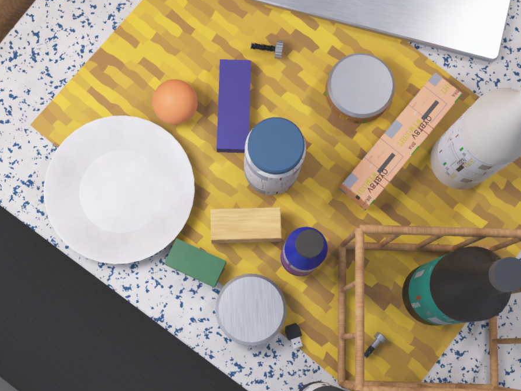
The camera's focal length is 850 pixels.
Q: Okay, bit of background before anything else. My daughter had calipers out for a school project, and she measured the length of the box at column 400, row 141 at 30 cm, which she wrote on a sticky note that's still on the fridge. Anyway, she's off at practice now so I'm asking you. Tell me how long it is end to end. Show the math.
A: Actual size = 30.0 cm (given)
So the length is 30.0 cm.
